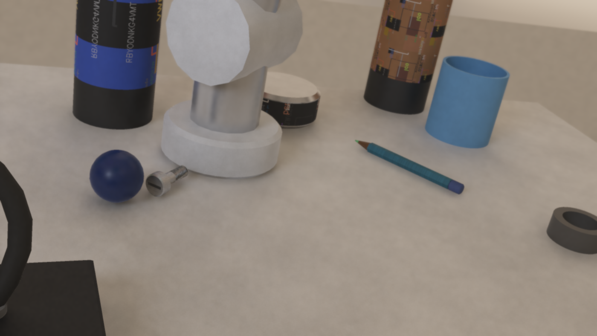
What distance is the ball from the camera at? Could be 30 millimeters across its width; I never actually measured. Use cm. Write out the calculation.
True size: about 3.9 cm
Edge pixels: (89, 176), (143, 176)
Apparent size = 143 - 89 = 54 px
Focal length: about 710 px
Distance from the camera = focal length * true size / apparent size = 710 * 3.9 / 54 = 51.3 cm
